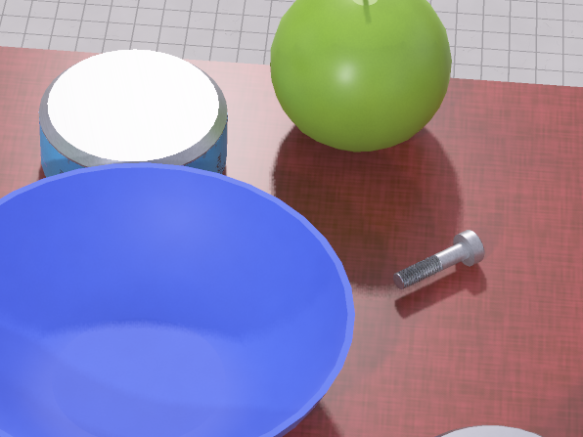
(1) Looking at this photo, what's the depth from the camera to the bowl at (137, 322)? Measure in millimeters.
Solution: 1132mm
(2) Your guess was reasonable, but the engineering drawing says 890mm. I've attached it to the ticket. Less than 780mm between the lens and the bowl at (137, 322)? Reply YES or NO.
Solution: NO
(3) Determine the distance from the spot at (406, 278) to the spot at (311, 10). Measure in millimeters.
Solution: 103mm
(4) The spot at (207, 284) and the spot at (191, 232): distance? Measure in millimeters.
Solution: 19mm
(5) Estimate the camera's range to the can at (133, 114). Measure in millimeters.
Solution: 930mm
